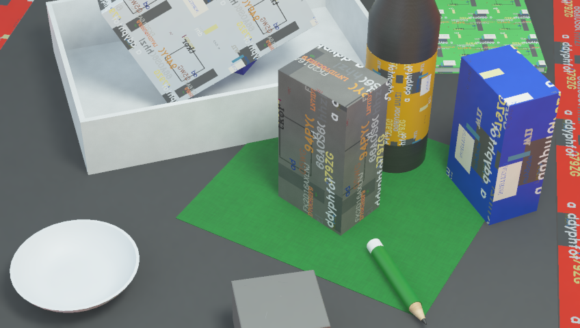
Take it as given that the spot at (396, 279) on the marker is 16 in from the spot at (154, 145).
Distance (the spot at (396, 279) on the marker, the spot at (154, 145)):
16 in
